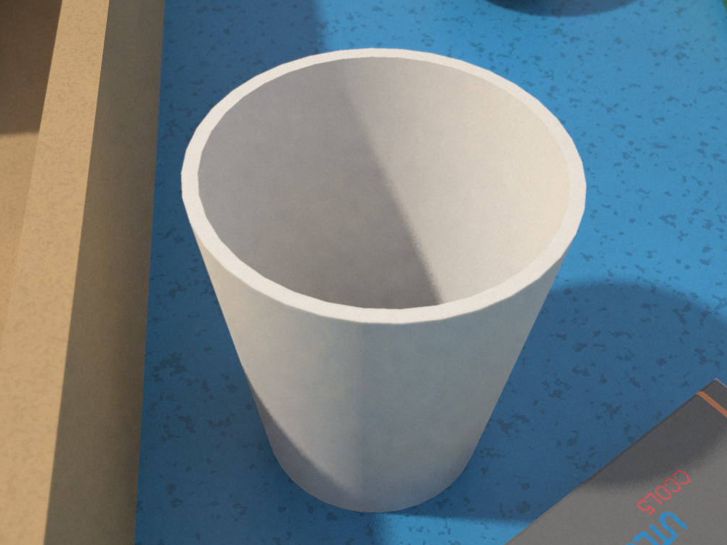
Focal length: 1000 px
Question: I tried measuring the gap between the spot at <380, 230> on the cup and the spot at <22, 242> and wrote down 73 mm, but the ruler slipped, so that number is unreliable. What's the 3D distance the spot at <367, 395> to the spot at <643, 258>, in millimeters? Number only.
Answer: 135

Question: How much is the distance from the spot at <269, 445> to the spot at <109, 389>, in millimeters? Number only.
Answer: 51

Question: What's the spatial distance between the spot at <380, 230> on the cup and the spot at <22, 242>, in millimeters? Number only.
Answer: 88

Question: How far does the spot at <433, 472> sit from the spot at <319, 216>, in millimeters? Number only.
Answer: 65

